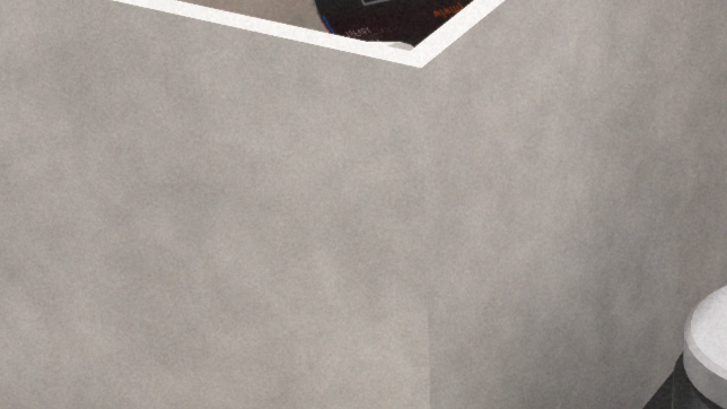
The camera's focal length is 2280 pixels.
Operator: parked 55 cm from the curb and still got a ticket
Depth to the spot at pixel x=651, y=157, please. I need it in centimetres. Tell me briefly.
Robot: The depth is 83 cm.
